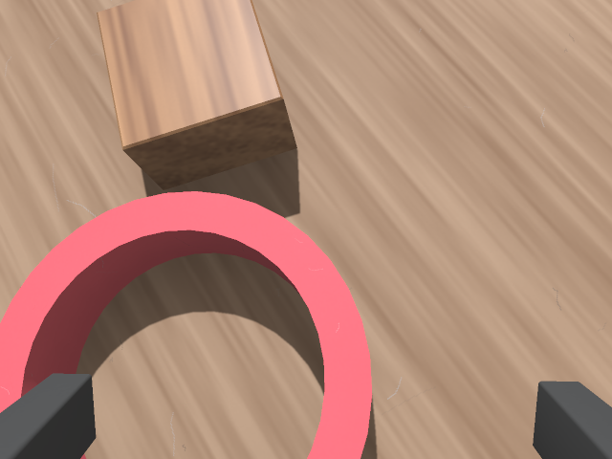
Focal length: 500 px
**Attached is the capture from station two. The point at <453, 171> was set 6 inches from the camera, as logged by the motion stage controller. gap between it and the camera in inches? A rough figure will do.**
6

